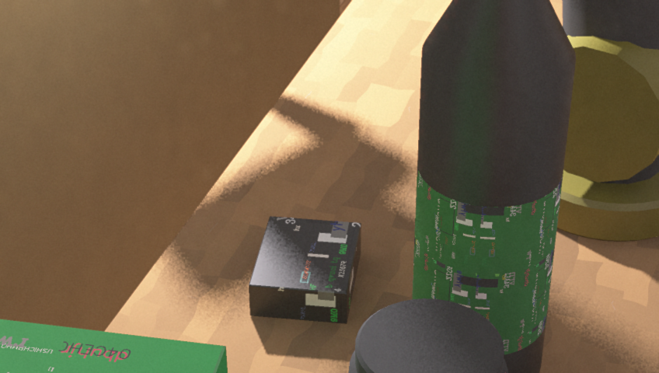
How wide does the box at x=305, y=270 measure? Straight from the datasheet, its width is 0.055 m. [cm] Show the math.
True size = 5.5 cm, as given
So the width is 5.5 cm.
